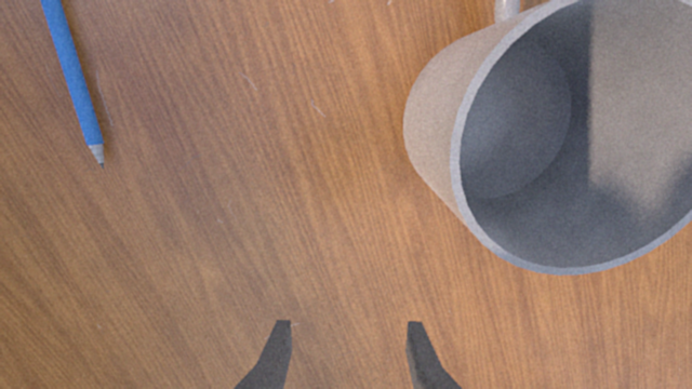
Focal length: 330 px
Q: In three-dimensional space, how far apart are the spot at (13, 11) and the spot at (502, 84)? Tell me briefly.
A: Roughly 24.5 cm.
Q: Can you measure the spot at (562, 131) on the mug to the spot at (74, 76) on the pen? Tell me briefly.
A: roughly 25.3 cm
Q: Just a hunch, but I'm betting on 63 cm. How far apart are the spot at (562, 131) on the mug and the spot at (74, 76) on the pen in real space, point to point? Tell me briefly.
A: ~25.3 cm
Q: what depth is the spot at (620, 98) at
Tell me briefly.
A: 14.2 cm or so.
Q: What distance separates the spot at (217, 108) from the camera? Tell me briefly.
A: It's 17.5 cm away.
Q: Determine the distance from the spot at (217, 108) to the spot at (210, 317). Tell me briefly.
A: They're about 13.4 cm apart.
